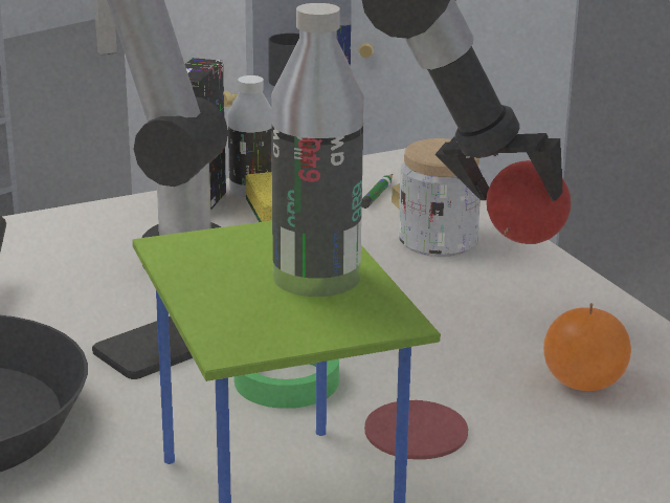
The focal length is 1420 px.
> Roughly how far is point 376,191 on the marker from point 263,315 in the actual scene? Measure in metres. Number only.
0.715
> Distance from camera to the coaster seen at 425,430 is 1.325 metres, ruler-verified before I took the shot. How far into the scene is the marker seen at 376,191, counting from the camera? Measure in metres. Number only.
1.828
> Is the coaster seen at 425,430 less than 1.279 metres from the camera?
No.
